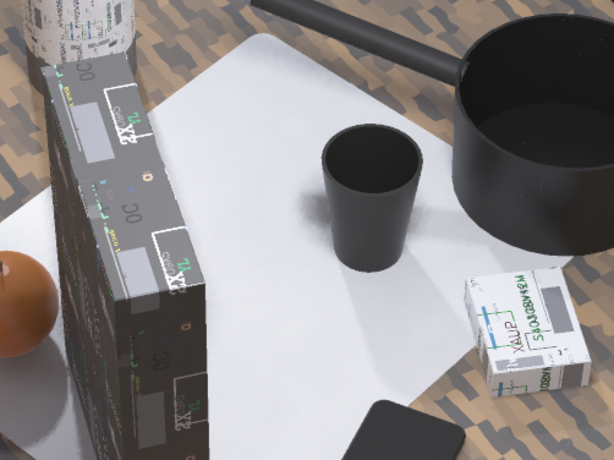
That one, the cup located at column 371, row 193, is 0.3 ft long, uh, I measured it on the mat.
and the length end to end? 0.3 ft
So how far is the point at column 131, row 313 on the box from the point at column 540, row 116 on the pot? 1.6 ft
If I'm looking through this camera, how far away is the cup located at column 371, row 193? 5 ft
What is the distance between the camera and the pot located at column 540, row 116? 5.5 ft
